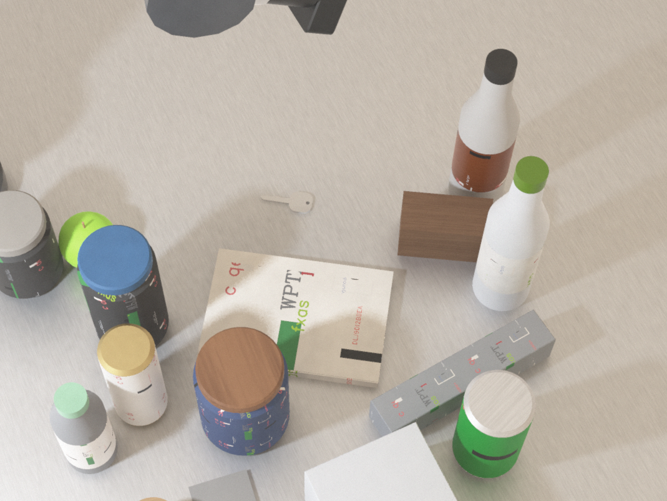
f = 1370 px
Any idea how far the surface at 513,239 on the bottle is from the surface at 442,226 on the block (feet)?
0.4

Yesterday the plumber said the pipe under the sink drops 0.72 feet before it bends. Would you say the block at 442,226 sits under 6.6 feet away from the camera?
yes

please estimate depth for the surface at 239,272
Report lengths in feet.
4.7

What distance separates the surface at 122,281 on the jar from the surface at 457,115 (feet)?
1.5

